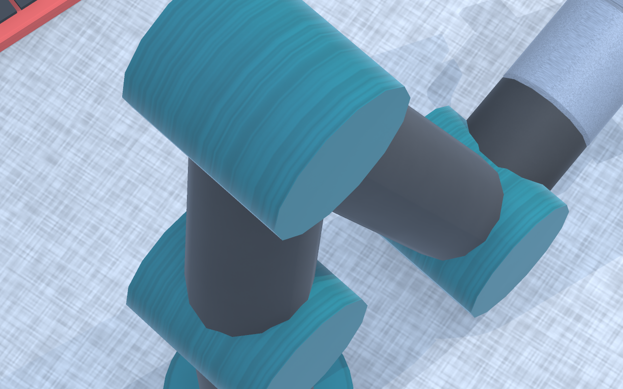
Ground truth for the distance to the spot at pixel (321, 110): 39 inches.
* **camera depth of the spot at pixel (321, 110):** 39 inches
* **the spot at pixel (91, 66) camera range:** 60 inches
